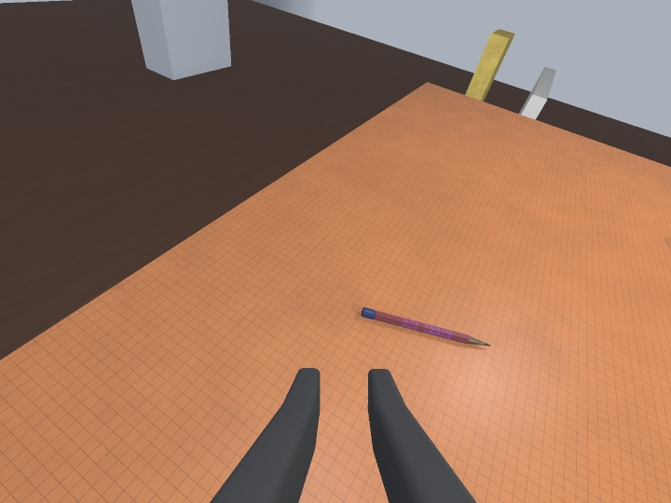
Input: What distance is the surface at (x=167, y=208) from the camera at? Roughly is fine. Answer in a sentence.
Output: Seen from the camera, the surface at (x=167, y=208) lies at a depth of 146 centimetres.
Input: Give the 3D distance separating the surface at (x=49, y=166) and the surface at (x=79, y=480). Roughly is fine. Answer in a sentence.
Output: The distance from the surface at (x=49, y=166) to the surface at (x=79, y=480) is 187 centimetres.
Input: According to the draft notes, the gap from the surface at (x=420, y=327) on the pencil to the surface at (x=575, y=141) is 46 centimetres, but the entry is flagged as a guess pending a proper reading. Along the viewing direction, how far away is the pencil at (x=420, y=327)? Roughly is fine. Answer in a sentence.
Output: The z-distance from the camera to the pencil at (x=420, y=327) is 29 centimetres.
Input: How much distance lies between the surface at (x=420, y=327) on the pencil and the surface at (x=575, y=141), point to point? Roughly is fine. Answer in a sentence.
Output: Between the surface at (x=420, y=327) on the pencil and the surface at (x=575, y=141), the distance is 69 centimetres.
